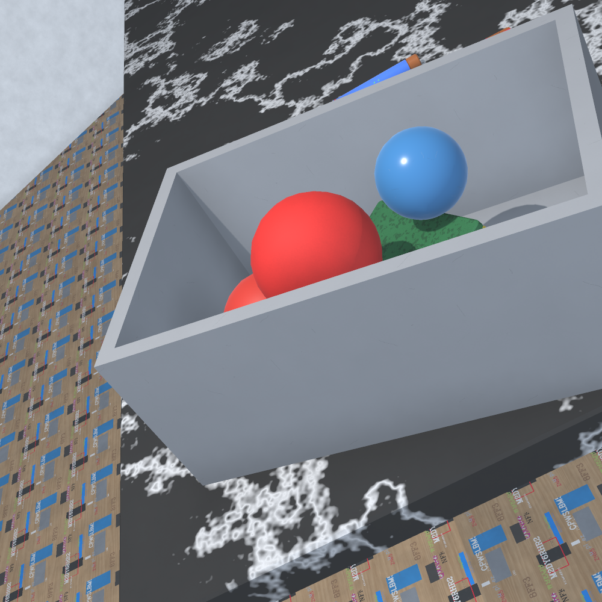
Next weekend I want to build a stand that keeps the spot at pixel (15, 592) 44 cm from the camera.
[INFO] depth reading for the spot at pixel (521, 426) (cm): 52.3
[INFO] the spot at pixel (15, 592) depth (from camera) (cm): 211.1
